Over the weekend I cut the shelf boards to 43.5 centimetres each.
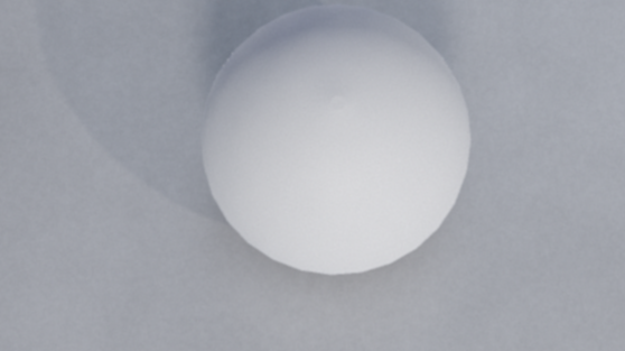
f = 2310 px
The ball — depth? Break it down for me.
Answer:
Physical size ≈ 4.2 cm
Edge pixels: (240, 44), (430, 234)
Apparent size = √((430 - 240)² + (234 - 44)²) = 269 px
Distance from the camera = focal length · physical size / apparent size = 2310 · 4.2 / 269 = 36.1 cm
